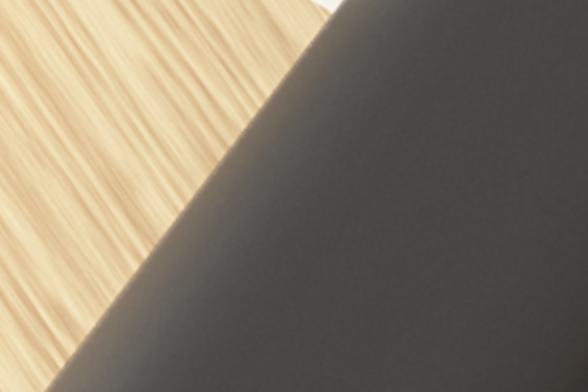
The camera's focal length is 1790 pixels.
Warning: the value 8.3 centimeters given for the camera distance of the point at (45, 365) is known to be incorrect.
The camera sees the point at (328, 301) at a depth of 21.9 centimeters.
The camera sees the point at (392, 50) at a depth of 23.8 centimeters.
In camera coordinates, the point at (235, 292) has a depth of 22.2 centimeters.
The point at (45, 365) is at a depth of 70.6 centimeters.
